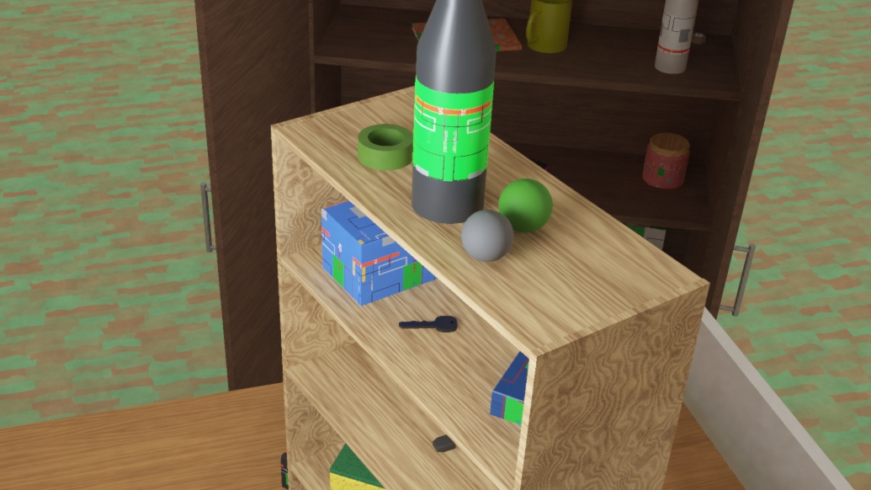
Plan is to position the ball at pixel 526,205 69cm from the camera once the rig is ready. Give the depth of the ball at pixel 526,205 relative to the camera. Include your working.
Real size ≈ 3.7 cm
Edges: (508, 218), (546, 189)
Apparent size = √((546 − 508)² + (218 − 189)²) = 48 px
Focal length ≈ 1130 px
Distance = focal length × real size / apparent size = 1130 × 3.7 / 48 = 87.1 cm
